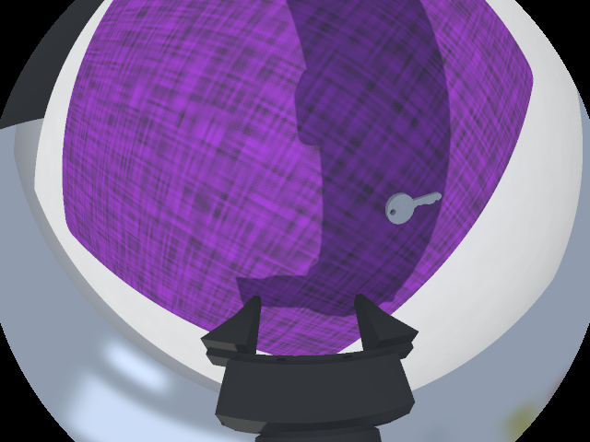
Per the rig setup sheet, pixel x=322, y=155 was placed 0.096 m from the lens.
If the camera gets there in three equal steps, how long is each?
0.032 m

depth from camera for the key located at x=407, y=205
0.103 m

